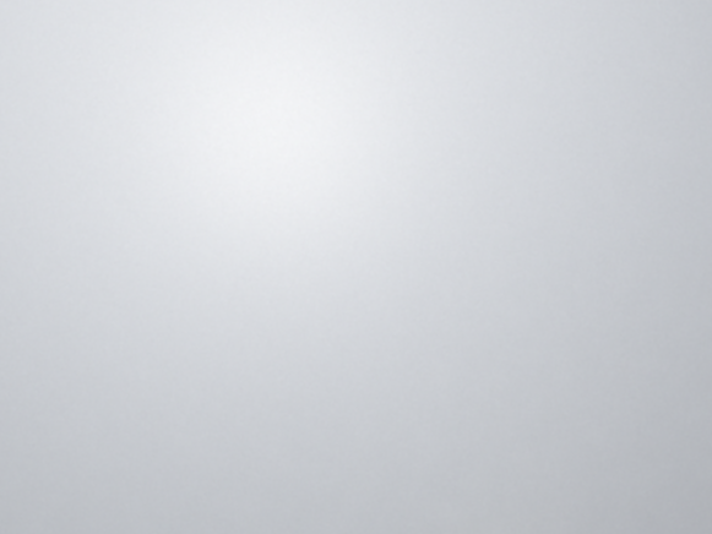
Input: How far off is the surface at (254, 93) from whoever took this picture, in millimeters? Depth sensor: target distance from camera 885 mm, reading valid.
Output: The z-distance from the camera to the surface at (254, 93) is 885 mm.
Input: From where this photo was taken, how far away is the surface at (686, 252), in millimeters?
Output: The depth of the surface at (686, 252) is 869 mm.
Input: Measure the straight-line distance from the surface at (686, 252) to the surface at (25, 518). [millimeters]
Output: The direct distance between the surface at (686, 252) and the surface at (25, 518) works out to 343 mm.
